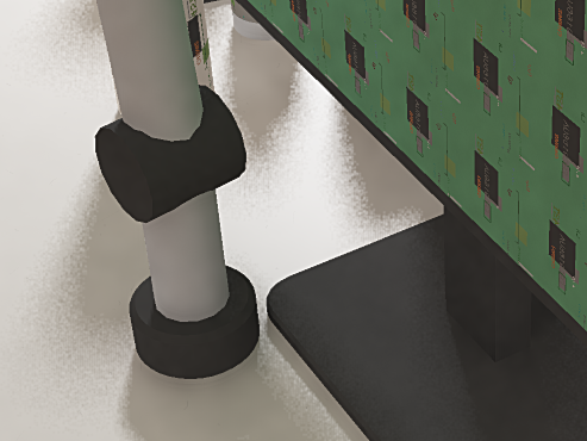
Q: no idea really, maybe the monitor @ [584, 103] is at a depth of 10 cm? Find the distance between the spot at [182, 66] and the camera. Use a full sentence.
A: Seen from the camera, the spot at [182, 66] lies at a depth of 94.6 cm.
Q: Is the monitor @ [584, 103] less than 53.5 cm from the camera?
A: no
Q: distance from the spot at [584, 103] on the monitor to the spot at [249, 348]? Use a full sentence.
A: The 3D distance between the spot at [584, 103] on the monitor and the spot at [249, 348] comes to 32.2 cm.
